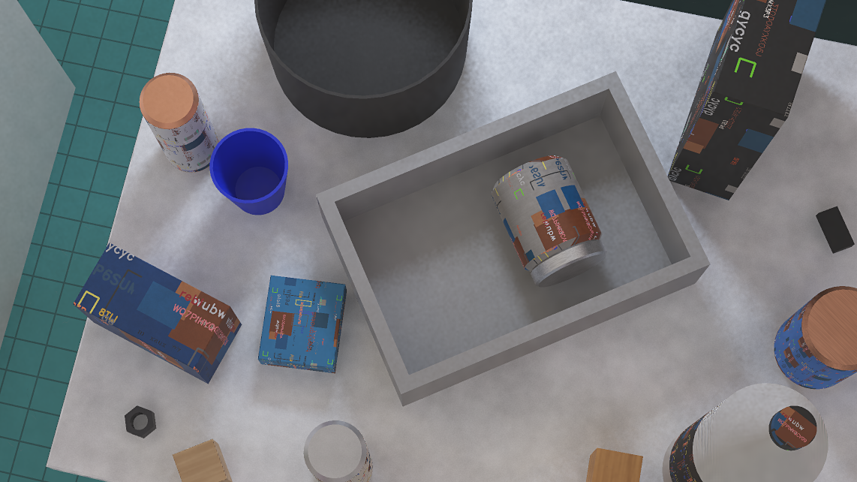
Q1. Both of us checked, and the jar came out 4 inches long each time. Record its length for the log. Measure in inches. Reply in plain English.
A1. The overall length of the jar works out to 4 inches.

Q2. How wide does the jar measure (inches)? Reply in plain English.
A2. Width-wise, the jar comes in at 3 inches.

